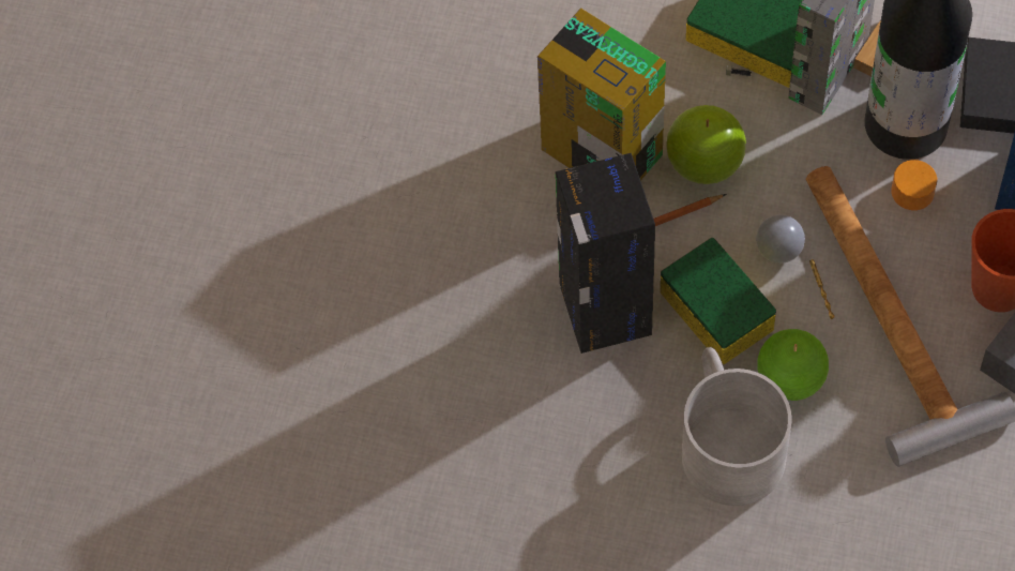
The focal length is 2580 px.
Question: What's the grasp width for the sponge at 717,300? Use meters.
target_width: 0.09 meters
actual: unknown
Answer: about 0.07 meters

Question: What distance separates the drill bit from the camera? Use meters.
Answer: about 2.27 meters

